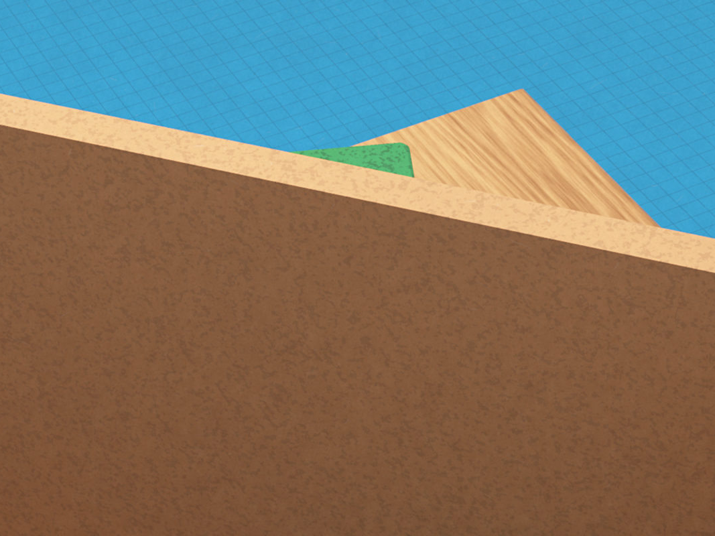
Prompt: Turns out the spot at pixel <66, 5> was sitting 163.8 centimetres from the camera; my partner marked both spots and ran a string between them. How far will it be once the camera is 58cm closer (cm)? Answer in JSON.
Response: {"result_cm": 105.8}

